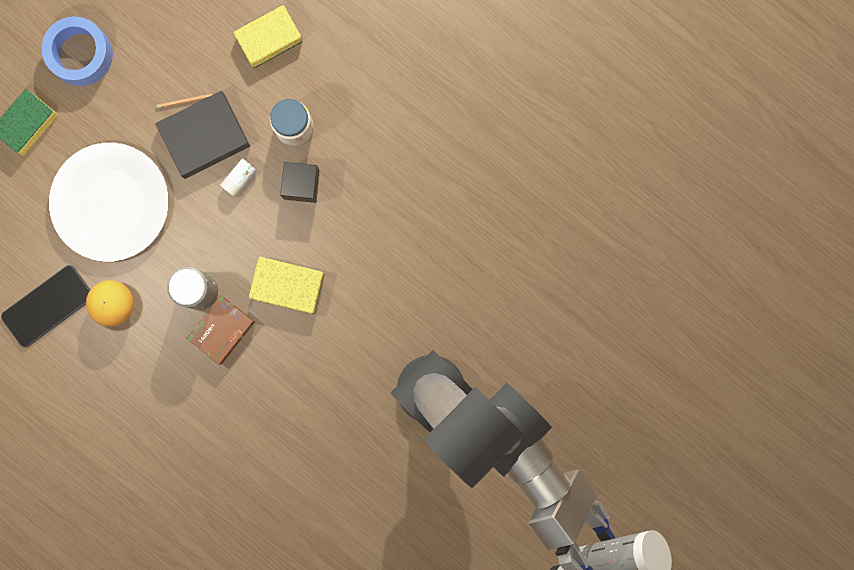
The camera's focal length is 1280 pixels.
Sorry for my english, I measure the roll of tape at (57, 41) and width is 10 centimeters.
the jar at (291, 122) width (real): 5 centimeters.
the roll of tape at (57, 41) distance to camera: 184 centimeters.
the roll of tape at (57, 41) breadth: 10 centimeters.
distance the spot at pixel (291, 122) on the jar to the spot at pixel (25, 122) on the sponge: 39 centimeters.
